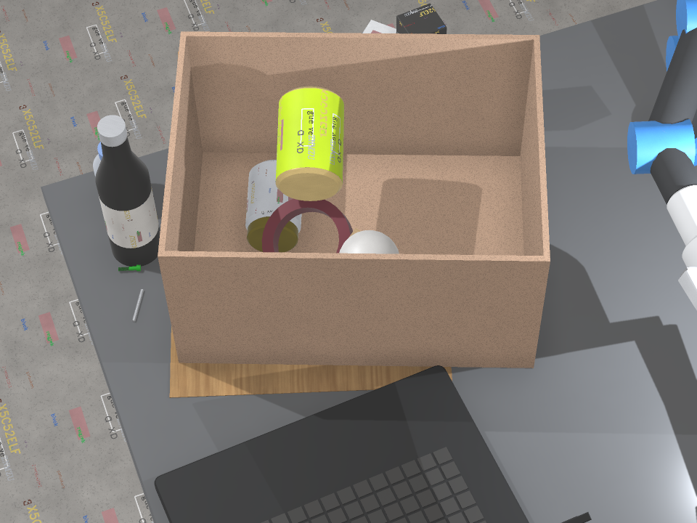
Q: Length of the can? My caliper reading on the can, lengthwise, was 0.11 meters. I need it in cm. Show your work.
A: Physical span ≈ 11.0 cm (given)
No estimate is needed, so the answer is 11.0 cm.
